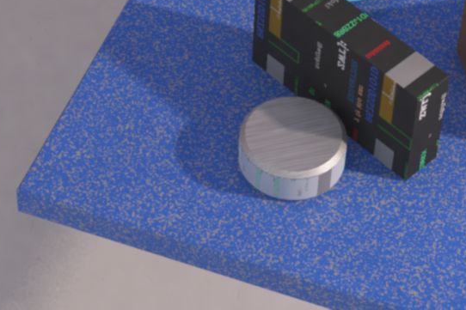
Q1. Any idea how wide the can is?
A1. 0.08 meters

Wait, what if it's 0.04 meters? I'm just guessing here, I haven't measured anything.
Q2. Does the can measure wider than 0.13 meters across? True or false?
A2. false

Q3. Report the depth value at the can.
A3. 1.42 meters

